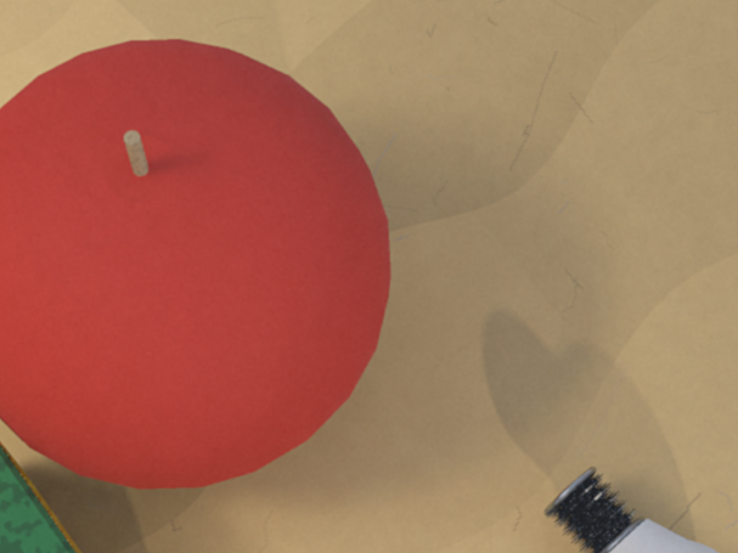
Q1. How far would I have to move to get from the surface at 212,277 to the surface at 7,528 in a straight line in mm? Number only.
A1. 58

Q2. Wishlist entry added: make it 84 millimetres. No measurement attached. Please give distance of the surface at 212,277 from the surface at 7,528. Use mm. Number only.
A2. 58

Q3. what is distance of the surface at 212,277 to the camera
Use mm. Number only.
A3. 212

